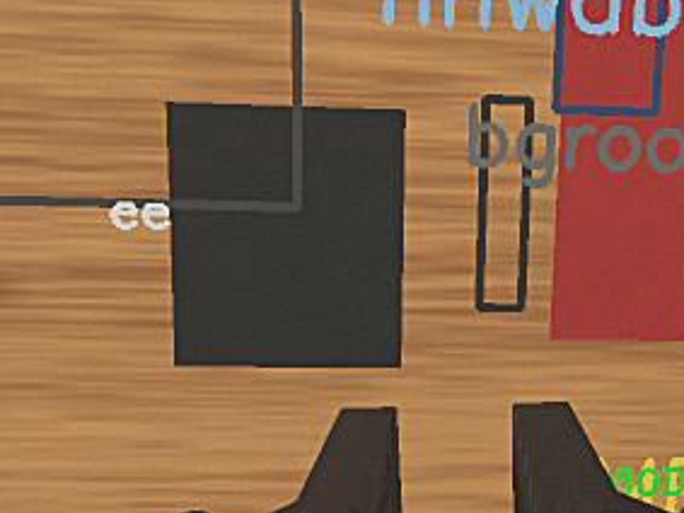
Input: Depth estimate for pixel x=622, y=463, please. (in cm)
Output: 16.4cm.
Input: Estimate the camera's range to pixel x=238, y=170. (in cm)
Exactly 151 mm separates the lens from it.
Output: 15.1cm.
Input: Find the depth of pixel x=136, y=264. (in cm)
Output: 15.4cm.
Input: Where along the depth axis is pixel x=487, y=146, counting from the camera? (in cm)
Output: 14.8cm.
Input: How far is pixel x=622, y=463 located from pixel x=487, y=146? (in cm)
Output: 6.2cm.
